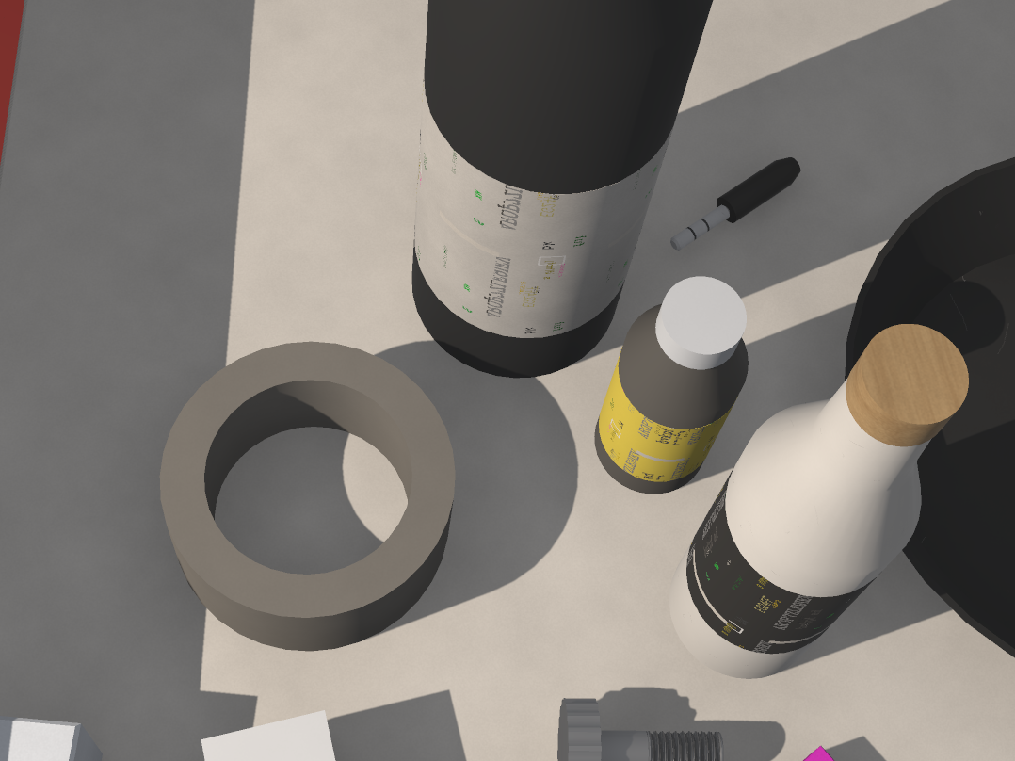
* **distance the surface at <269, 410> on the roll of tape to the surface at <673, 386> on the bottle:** 6.4 in
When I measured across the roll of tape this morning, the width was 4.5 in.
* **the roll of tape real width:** 4.5 in
